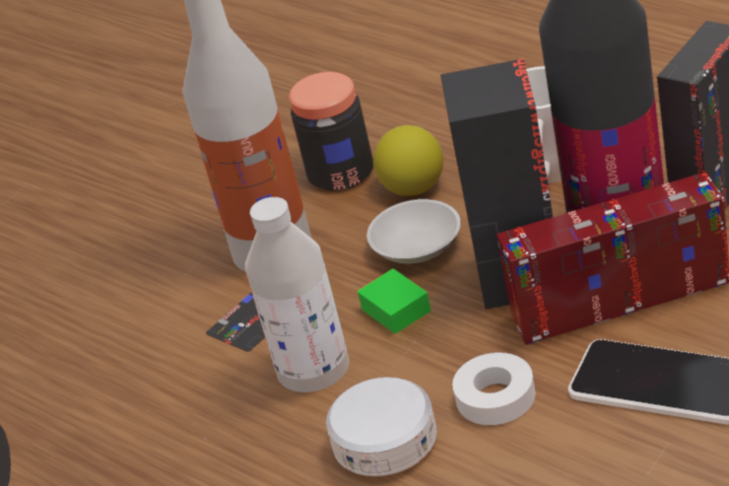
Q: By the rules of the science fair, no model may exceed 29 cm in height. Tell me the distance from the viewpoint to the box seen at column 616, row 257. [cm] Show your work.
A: Physical span: about 9.9 cm
Endpoints: (602, 203), (633, 311)
Apparent span = sqrt((633 - 602)^2 + (311 - 203)^2) = 112 px
Focal length: about 1780 px
Depth = focal length * physical span / apparent span = 1780 * 9.9 / 112 = 157.3 cm
